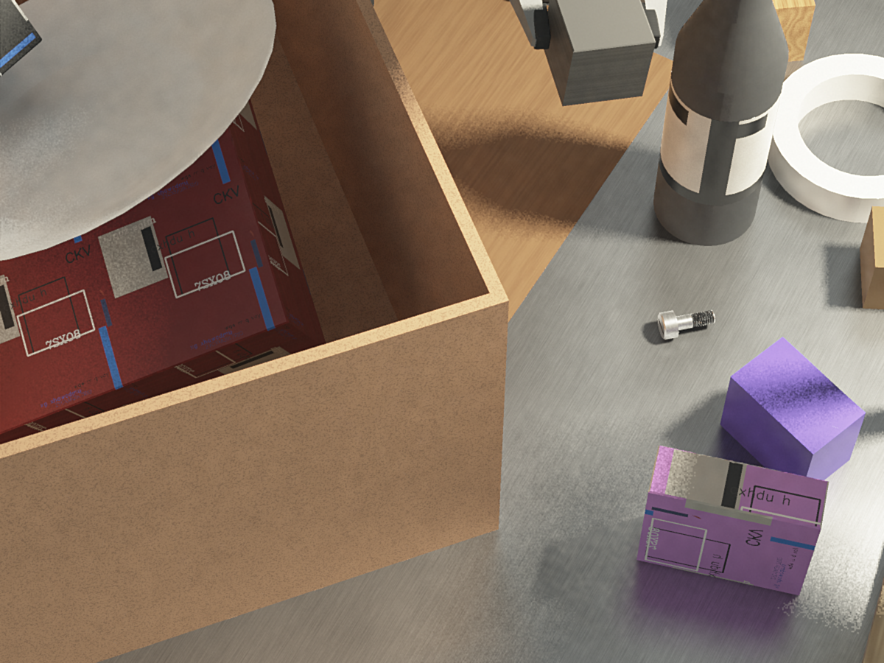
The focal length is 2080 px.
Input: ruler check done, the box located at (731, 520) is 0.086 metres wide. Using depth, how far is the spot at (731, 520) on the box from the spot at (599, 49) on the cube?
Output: 0.289 metres
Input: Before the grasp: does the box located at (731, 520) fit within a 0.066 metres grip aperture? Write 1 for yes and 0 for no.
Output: 0
